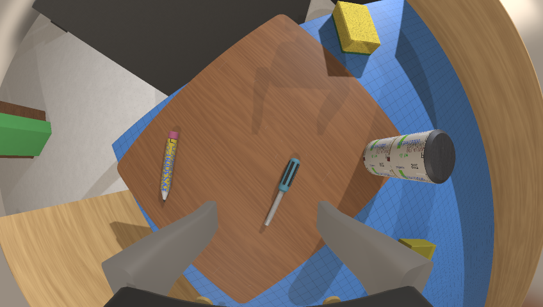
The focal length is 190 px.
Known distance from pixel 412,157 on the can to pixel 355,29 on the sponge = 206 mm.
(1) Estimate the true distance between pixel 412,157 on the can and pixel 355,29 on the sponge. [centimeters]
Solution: 20.6
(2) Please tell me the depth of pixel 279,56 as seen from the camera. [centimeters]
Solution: 26.7
